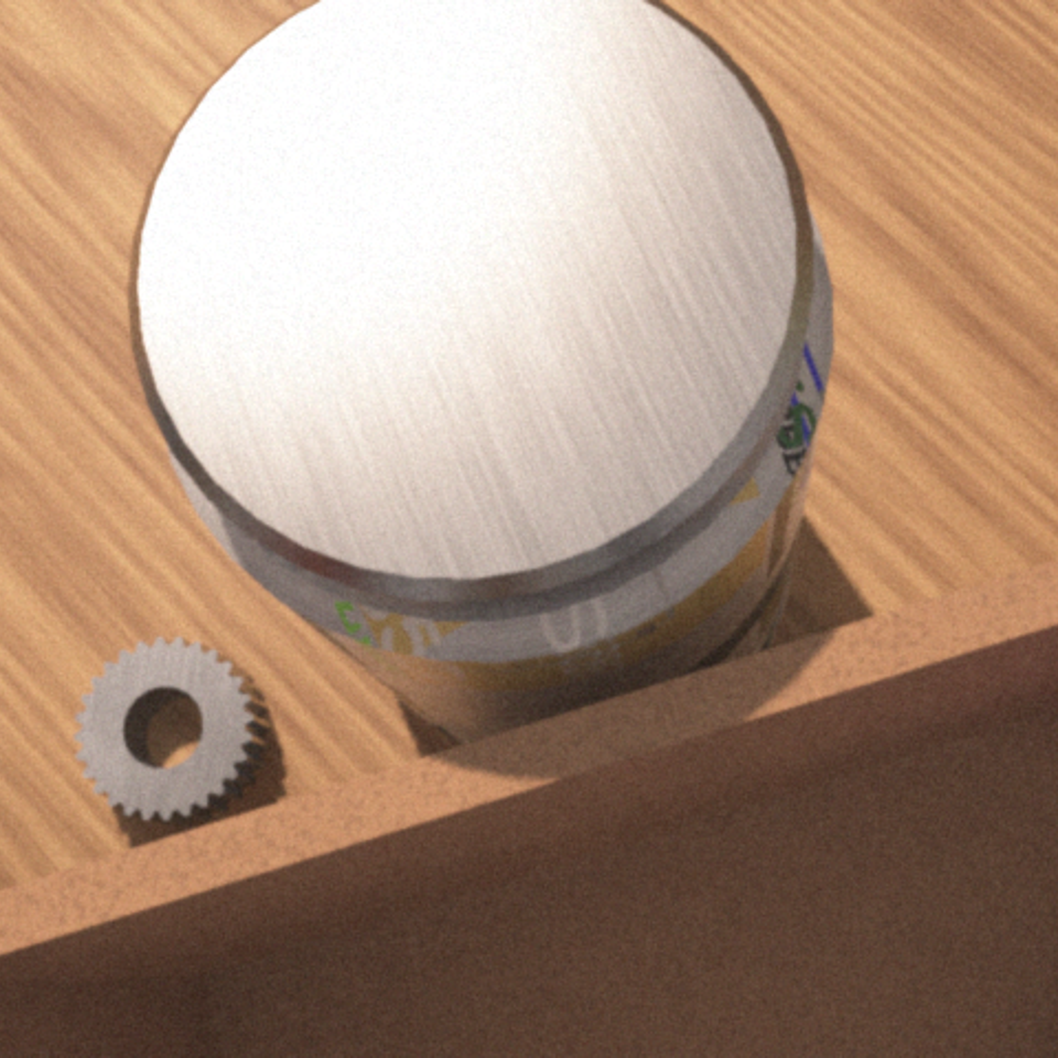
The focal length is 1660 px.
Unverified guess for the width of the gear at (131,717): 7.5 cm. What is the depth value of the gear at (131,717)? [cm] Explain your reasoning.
Actual size ≈ 3.4 cm
Opposite edges: (96, 689), (254, 780)
Size in the image = sqrt((254 - 96)^2 + (780 - 689)^2) = 182 px
Depth = focal length * actual size / size in the image = 1660 * 3.4 / 182 = 31.0 cm
